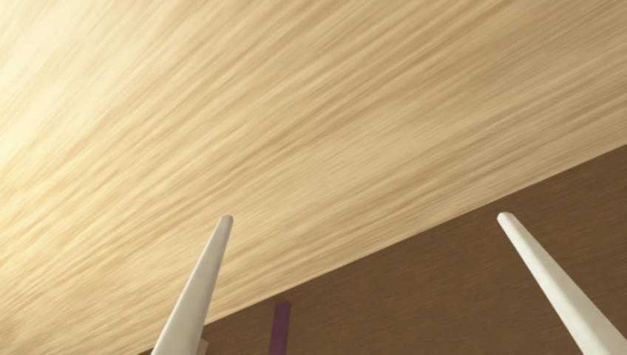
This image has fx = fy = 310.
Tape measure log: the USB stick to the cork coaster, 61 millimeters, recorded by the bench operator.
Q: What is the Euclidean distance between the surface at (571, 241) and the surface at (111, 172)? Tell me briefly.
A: Taking depth into account, the surface at (571, 241) and the surface at (111, 172) are 1997 millimeters apart.
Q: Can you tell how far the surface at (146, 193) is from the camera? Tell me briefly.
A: Seen from the camera, the surface at (146, 193) lies at a depth of 346 millimeters.
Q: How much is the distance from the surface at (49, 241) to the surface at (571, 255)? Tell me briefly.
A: The surface at (49, 241) and the surface at (571, 255) are 2124 millimeters apart.
